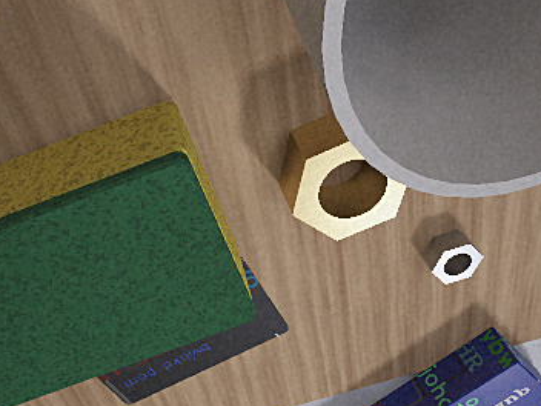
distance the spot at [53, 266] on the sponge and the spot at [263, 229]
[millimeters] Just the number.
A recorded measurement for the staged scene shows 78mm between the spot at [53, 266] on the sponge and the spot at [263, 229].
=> 78
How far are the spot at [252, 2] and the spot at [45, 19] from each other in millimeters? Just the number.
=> 55
